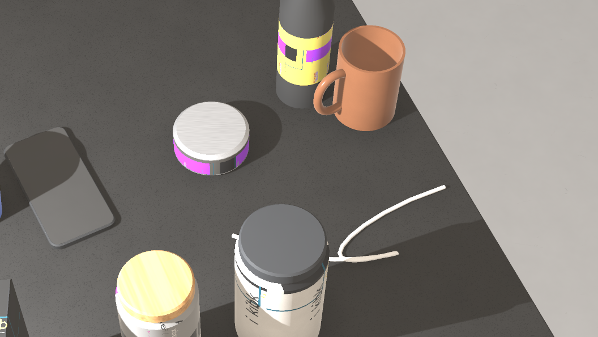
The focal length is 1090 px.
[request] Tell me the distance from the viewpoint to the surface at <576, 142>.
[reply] 2258 mm
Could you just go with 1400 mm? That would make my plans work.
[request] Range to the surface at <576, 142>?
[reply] 2258 mm
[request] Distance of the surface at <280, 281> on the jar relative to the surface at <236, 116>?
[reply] 307 mm
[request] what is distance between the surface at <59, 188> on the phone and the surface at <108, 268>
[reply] 115 mm
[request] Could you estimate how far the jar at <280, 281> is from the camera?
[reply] 955 mm
